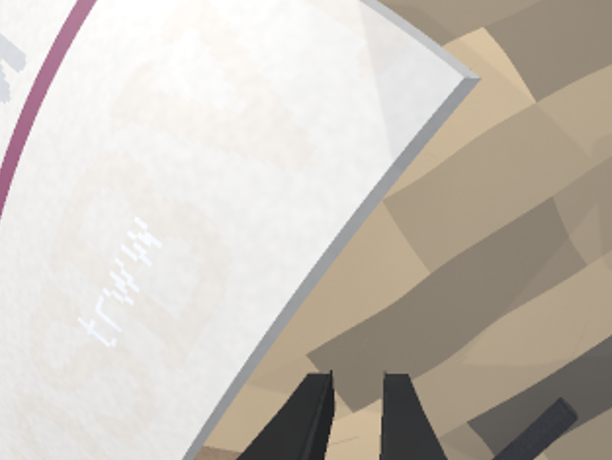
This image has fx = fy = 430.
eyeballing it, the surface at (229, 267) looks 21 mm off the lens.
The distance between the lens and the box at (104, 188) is 27 mm.
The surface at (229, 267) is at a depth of 26 mm.
